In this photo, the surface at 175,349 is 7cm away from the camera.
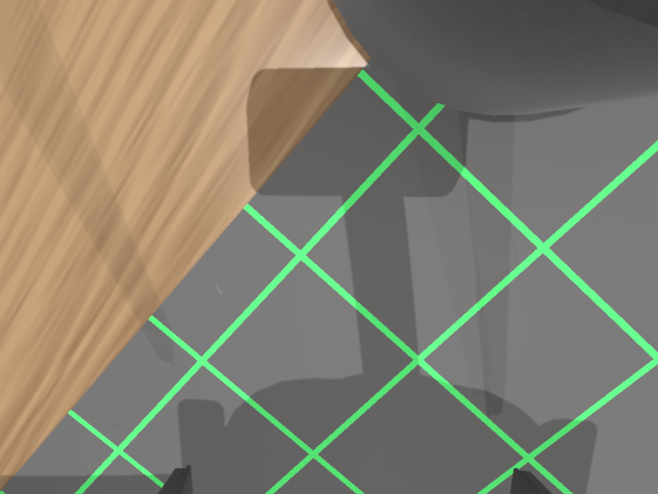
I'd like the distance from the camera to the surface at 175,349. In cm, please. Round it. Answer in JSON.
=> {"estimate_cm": 7}
